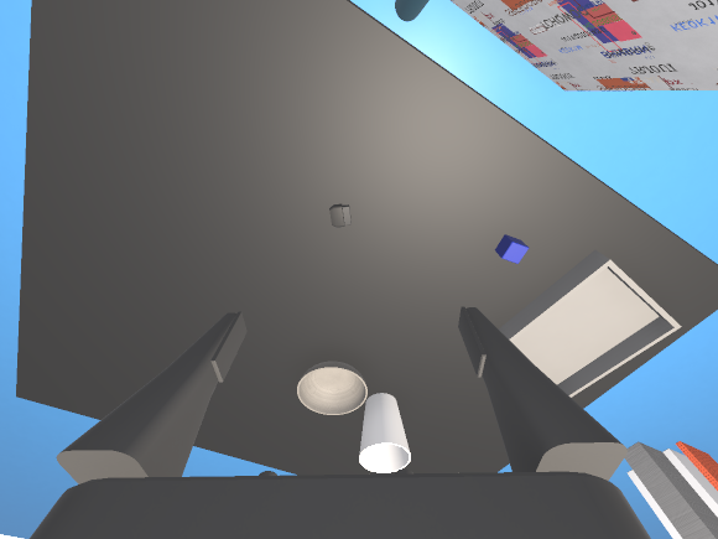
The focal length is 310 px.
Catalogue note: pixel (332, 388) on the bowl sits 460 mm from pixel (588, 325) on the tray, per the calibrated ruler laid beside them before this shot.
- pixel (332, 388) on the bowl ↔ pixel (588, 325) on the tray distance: 460 mm.
